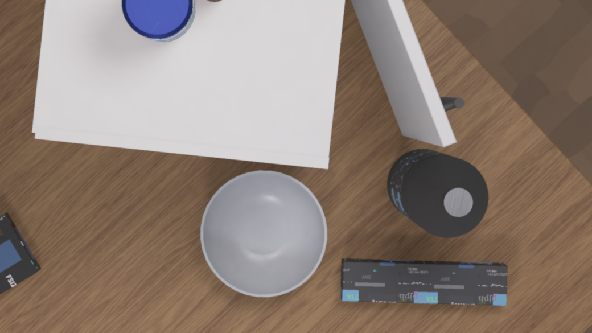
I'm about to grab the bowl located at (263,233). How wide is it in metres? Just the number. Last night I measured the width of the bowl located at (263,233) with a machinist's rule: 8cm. 0.08
